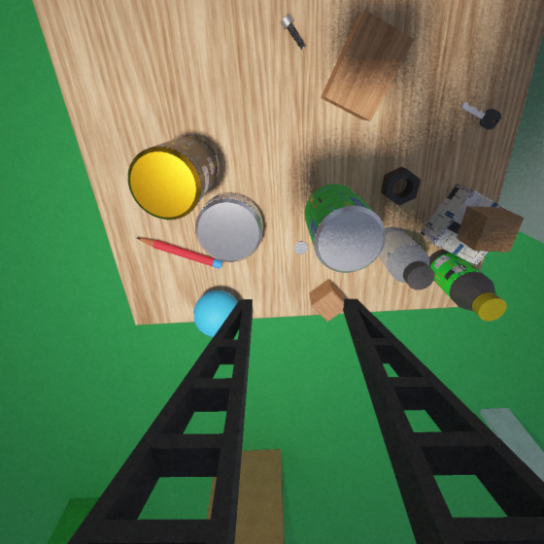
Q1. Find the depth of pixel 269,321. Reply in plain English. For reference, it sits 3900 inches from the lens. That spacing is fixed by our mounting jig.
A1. 3900 inches can't be right. It looks like about 58.2 inches.

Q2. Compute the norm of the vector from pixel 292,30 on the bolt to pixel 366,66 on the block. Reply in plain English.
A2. Roughly 3.4 inches.

